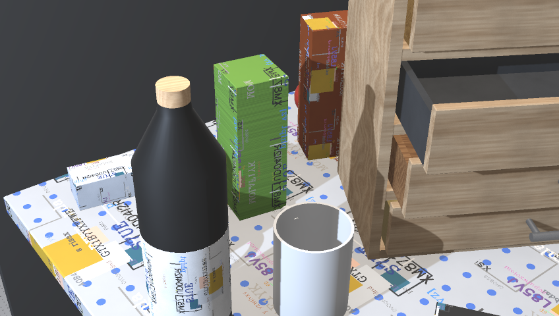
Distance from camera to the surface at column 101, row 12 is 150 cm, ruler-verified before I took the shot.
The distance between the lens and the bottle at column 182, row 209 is 91 cm.
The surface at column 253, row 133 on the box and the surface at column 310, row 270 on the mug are 30 cm apart.
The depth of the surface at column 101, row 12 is 150 cm.
